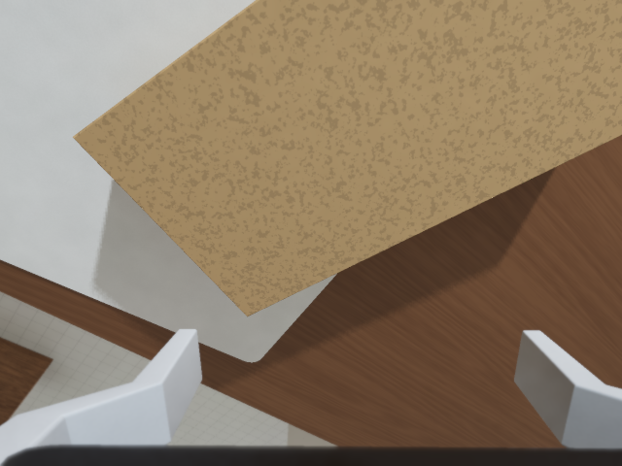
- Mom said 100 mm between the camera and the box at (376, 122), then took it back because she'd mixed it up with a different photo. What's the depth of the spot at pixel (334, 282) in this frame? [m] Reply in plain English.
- Depth: 0.264 meters.
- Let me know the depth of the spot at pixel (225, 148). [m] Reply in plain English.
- I'd estimate 0.157 meters.
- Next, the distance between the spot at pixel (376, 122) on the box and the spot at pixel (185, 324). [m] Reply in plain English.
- approx 0.218 meters
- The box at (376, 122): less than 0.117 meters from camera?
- No
